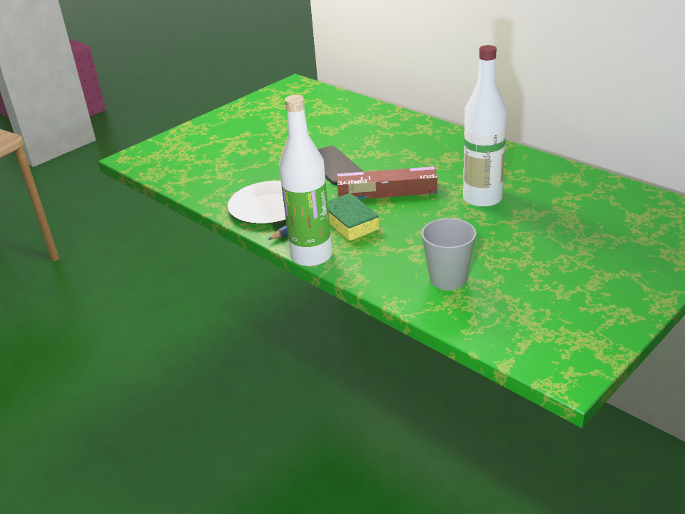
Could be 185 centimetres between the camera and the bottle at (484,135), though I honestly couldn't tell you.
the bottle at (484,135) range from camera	146 centimetres
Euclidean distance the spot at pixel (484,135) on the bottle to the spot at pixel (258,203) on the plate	47 centimetres
